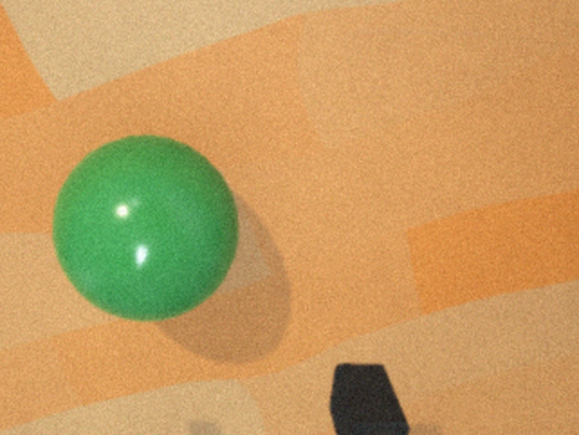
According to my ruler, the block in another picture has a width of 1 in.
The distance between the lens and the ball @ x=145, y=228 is 6 in.
